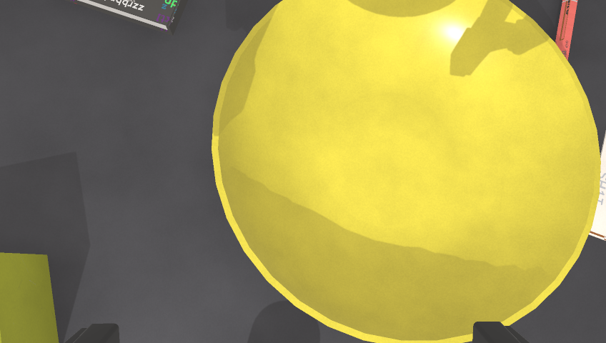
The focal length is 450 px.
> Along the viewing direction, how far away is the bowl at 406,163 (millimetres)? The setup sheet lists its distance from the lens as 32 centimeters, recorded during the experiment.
320 millimeters
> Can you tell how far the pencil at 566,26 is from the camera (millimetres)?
346 millimeters
